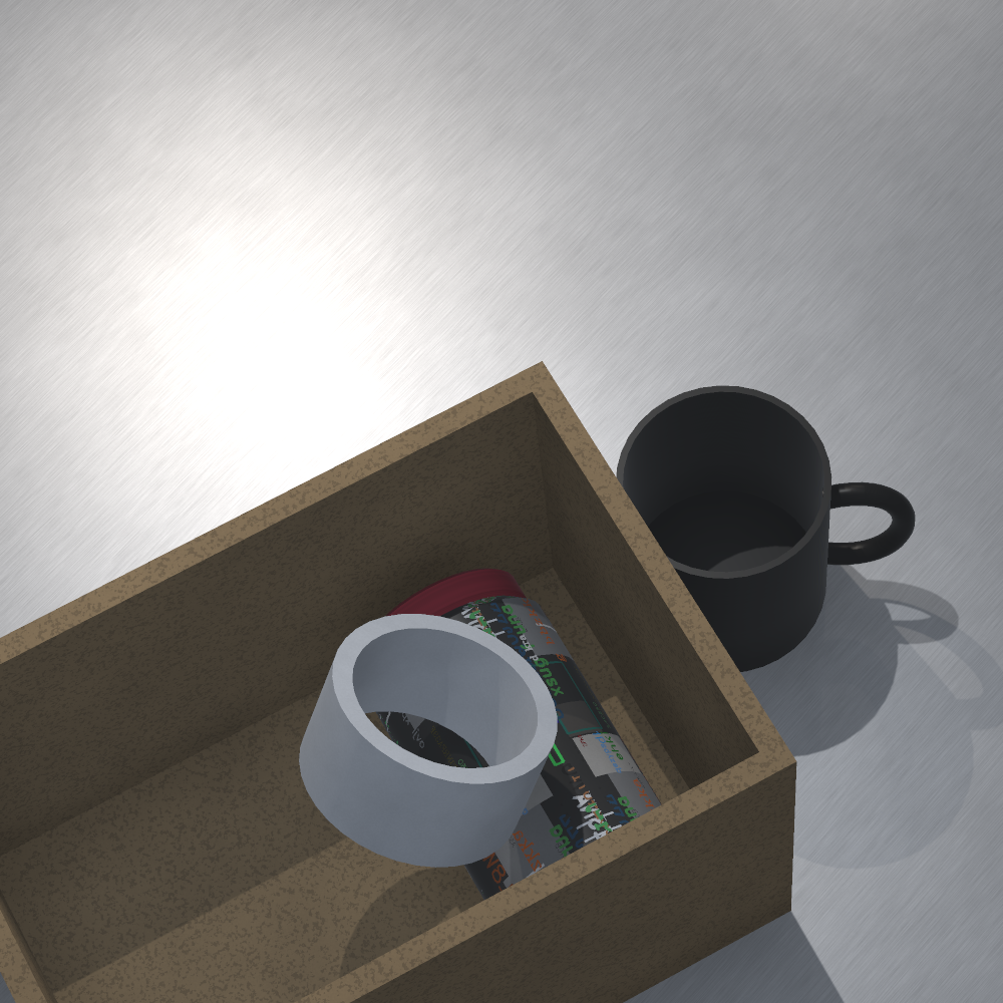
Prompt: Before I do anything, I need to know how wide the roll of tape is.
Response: Approximately 0.09 metres.

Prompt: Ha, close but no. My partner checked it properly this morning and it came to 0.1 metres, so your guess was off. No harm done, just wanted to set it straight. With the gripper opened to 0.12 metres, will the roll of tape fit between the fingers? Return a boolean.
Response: True

